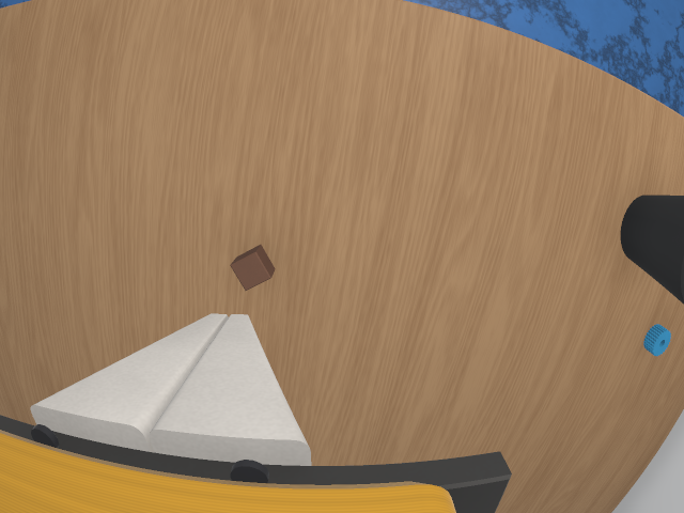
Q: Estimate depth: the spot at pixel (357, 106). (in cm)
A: 21.5 cm
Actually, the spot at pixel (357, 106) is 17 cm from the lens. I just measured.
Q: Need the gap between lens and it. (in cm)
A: 17 cm
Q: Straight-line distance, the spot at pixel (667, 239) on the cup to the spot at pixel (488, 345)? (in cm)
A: 12.1 cm
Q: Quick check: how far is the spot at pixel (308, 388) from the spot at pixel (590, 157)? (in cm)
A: 21.4 cm
